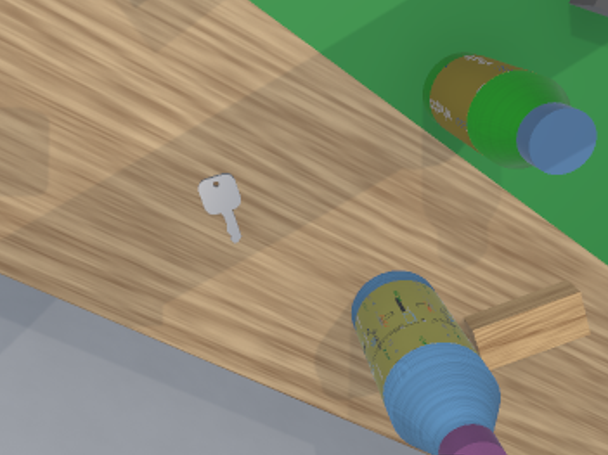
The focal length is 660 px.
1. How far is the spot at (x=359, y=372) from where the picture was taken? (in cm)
About 48.6 centimetres.
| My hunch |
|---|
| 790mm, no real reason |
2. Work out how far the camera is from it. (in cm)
About 48.6 centimetres.
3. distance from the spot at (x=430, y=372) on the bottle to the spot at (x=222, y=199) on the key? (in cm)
About 16.5 centimetres.
